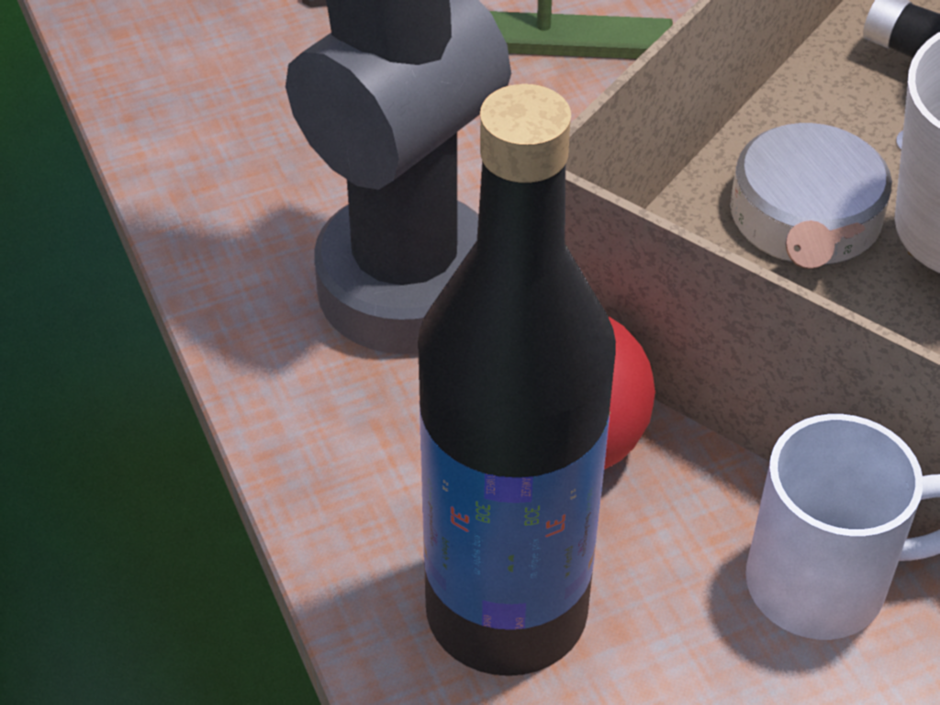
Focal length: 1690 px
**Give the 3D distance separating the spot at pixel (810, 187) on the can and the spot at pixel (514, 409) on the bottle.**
roughly 35.8 cm

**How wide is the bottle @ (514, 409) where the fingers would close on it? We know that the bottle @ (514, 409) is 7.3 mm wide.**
7.3 mm can't be right. It looks like about 7.3 cm.

